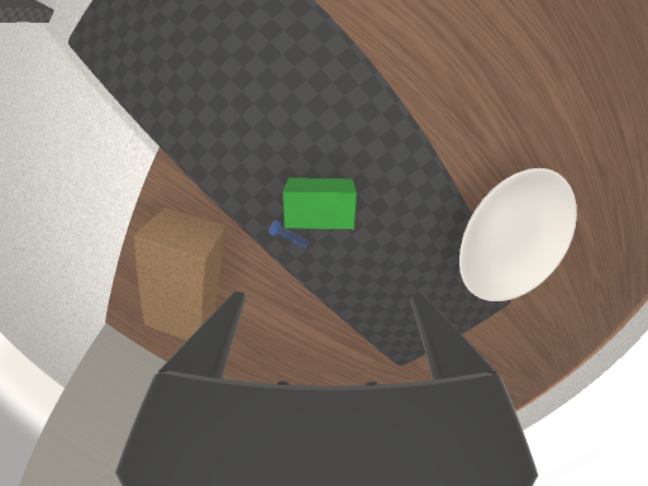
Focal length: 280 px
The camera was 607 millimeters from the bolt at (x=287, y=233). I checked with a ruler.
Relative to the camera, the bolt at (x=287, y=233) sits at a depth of 607 millimeters.
